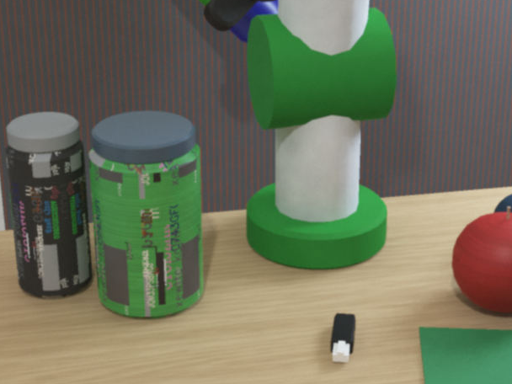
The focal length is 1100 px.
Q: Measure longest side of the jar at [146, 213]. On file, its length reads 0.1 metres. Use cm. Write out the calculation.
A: Physical size ~ 10.0 cm (as stated)
Answer: 10.0 cm
